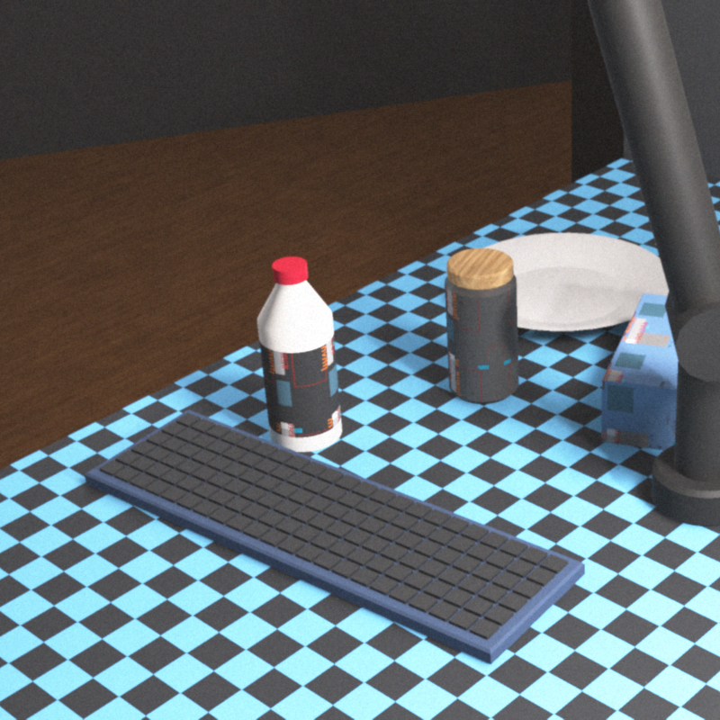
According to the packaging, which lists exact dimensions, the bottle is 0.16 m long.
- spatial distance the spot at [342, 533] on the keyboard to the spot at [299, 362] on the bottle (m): 0.16
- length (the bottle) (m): 0.16
